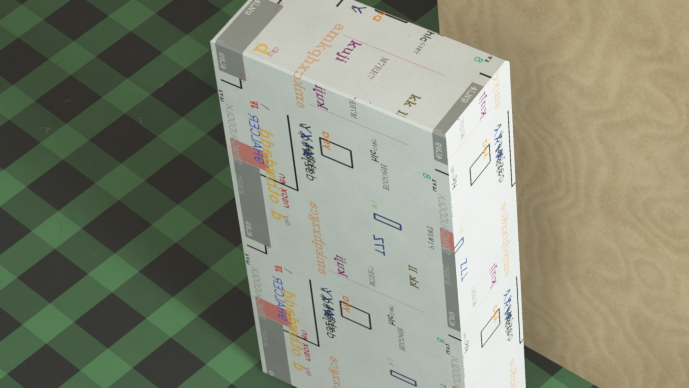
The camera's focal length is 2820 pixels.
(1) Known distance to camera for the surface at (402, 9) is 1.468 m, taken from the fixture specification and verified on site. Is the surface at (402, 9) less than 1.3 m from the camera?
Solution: no
